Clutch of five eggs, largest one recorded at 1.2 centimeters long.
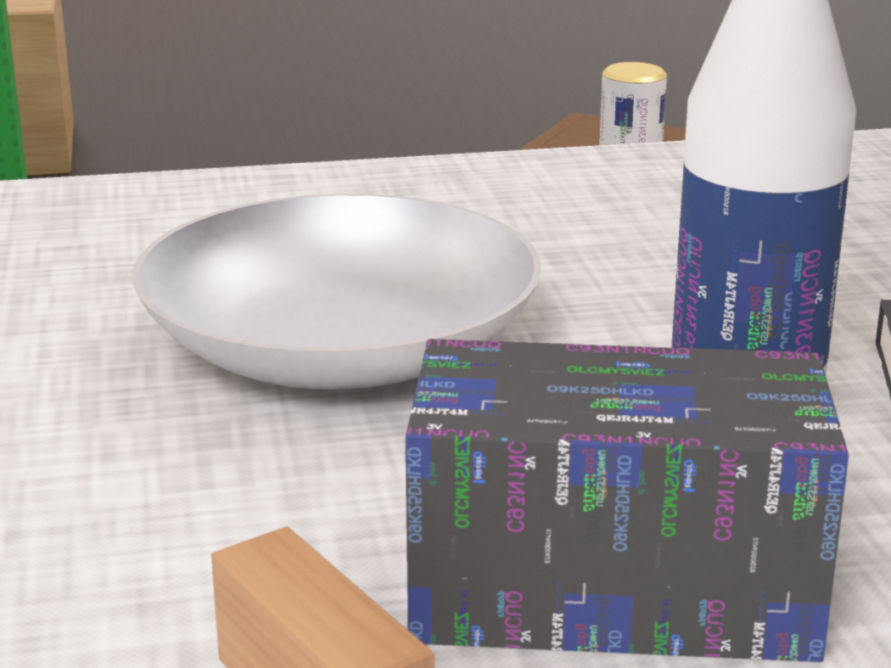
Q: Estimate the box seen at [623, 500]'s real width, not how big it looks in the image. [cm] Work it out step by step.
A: Distance from the camera: about 47.4 cm
Opposite edges: (406, 488), (841, 508)
Size in the image = sqrt((841 - 406)^2 + (508 - 488)^2) = 435 px
Focal length: about 1580 px
Real size = distance from the camera * size in the image / focal length = 47.4 * 435 / 1580 = 13.1 cm
